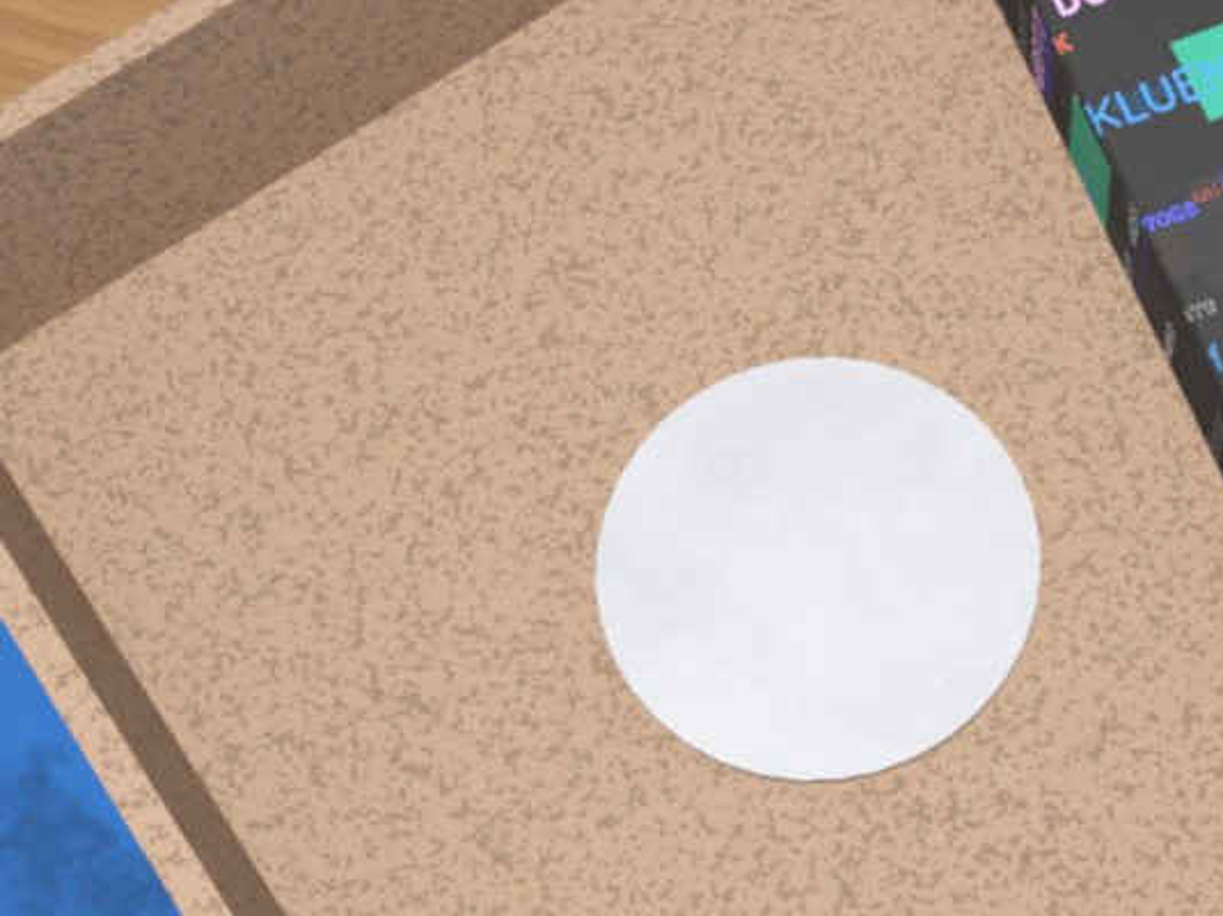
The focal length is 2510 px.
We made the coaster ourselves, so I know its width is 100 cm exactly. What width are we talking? 100 cm can't be right. It looks like about 100 millimetres.
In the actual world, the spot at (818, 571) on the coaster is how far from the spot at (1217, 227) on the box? 118 millimetres
